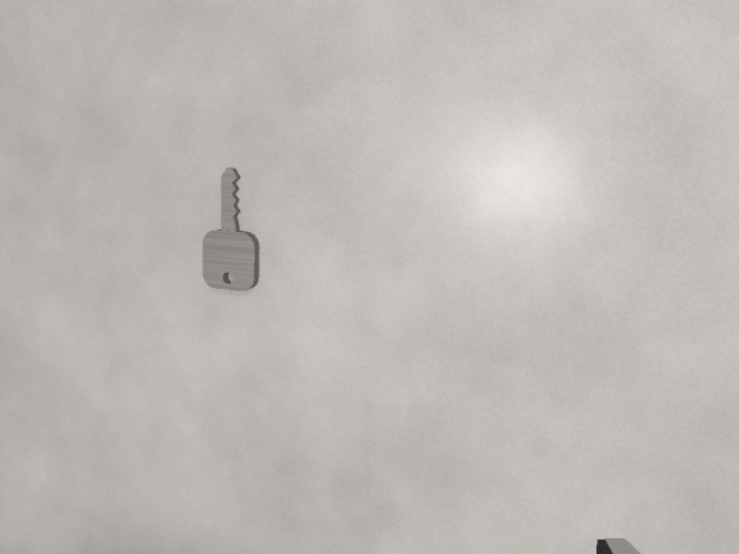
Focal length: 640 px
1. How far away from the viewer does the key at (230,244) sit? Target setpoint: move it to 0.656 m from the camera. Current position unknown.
around 0.214 m
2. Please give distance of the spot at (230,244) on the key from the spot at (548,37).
around 0.118 m
